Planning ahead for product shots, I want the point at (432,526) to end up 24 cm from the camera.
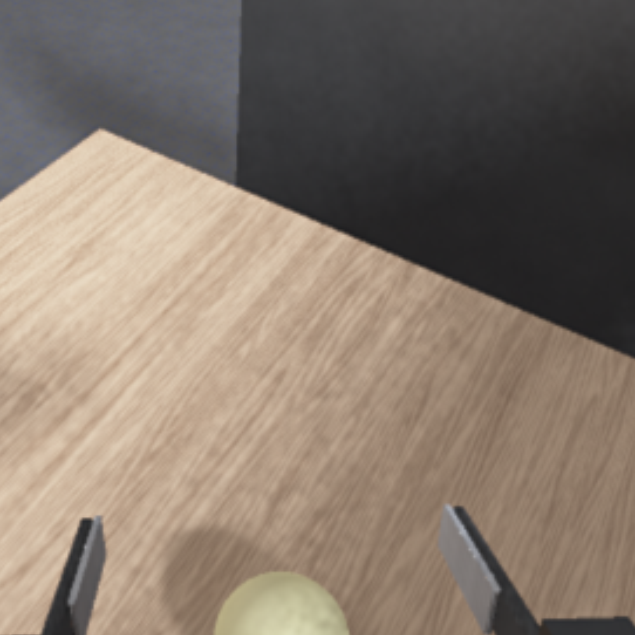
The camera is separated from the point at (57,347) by 35.4 cm.
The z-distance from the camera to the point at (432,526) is 31.2 cm.
